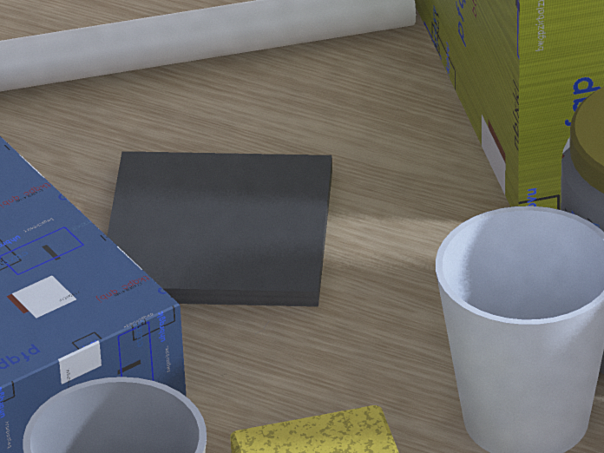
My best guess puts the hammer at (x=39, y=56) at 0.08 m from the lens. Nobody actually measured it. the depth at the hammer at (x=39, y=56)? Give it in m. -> 1.85 m
